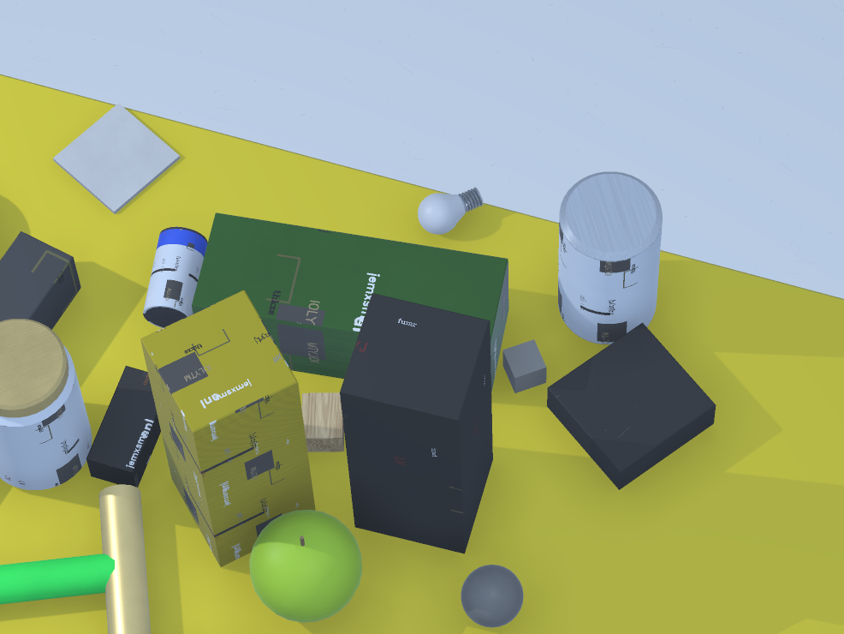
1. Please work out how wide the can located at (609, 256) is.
0.06 meters
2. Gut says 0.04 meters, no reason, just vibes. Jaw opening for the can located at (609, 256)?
0.06 meters
